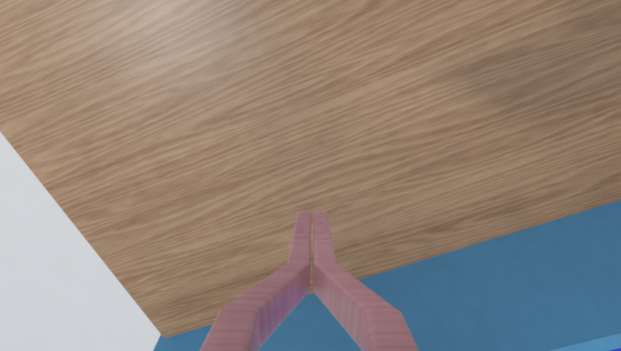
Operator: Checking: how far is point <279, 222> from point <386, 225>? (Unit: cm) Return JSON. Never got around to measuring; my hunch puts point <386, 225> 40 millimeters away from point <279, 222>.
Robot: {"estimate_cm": 14.5}
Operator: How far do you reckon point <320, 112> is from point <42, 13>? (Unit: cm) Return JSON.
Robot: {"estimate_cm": 31.4}
